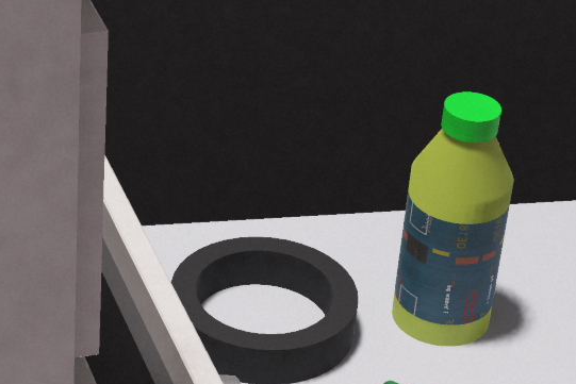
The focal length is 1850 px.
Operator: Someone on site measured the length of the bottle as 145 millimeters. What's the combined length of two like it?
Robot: 290 millimeters.
